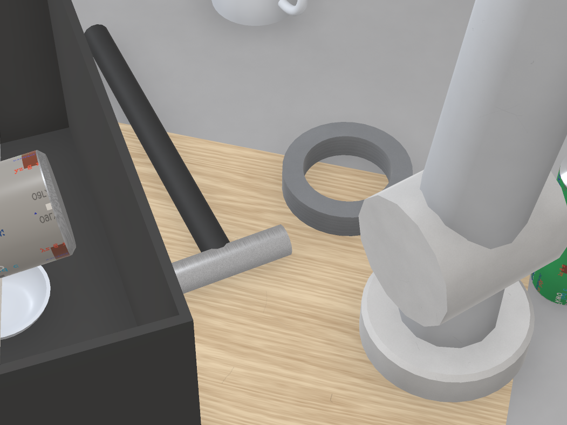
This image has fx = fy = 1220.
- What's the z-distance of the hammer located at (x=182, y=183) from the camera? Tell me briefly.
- Relative to the camera, the hammer located at (x=182, y=183) sits at a depth of 102.3 cm.
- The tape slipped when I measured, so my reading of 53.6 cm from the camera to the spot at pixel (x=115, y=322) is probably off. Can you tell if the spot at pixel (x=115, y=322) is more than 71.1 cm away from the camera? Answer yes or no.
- Yes
